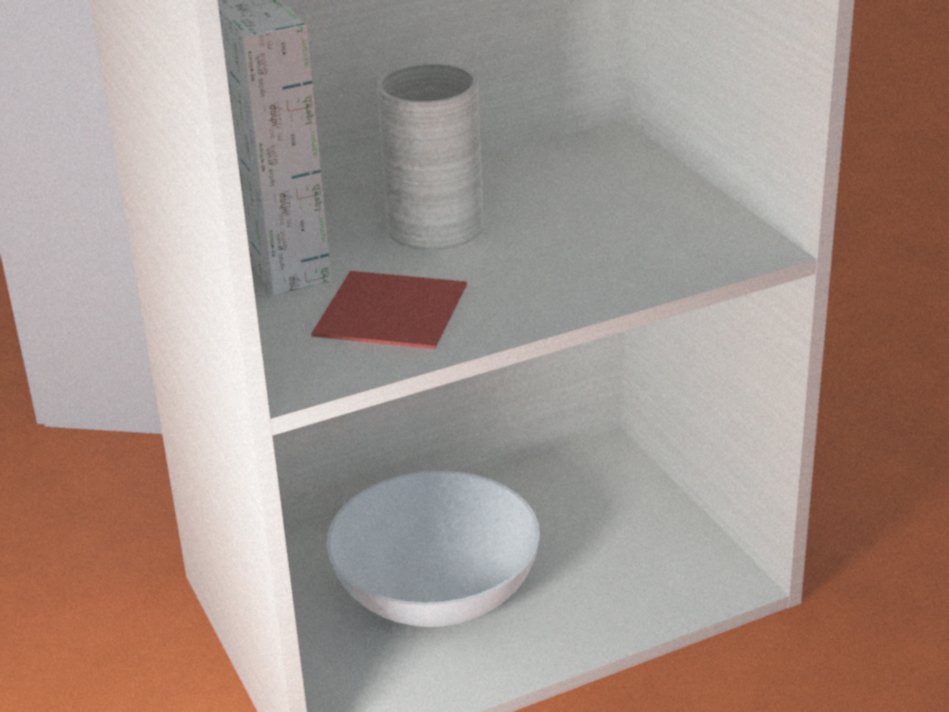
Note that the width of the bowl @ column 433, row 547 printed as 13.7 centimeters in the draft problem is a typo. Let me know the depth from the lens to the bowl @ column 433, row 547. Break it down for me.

True size: about 15.8 cm
Edges: (327, 548), (537, 548)
Size in pixels = 537 - 327 = 210 px
Focal length: about 1680 px
Depth = focal length * true size / size in pixels = 1680 * 15.8 / 210 = 126.4 cm
